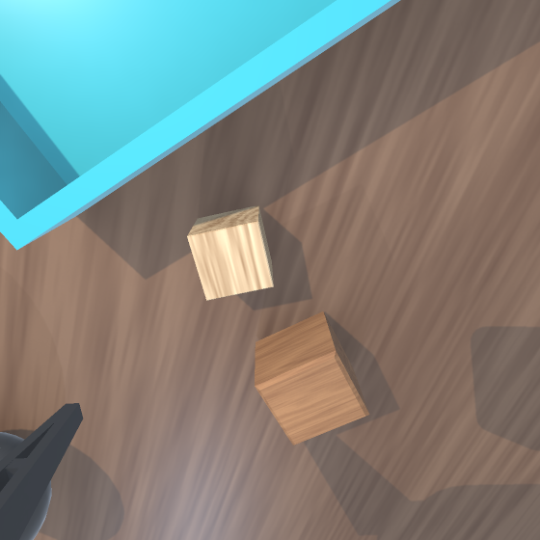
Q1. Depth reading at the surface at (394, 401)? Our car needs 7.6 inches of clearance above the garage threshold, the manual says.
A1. about 7.3 inches

